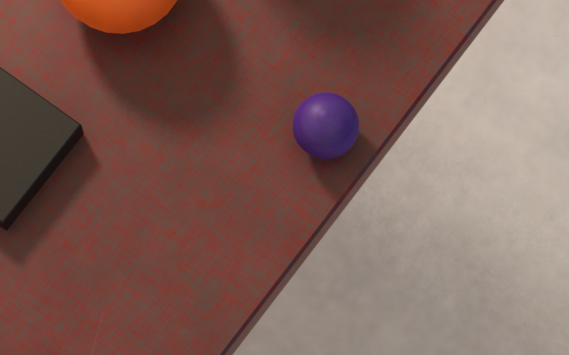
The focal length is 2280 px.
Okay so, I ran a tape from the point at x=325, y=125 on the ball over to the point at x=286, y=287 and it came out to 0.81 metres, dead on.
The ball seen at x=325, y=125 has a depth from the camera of 1.33 metres.
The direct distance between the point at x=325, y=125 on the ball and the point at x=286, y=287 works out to 0.81 metres.
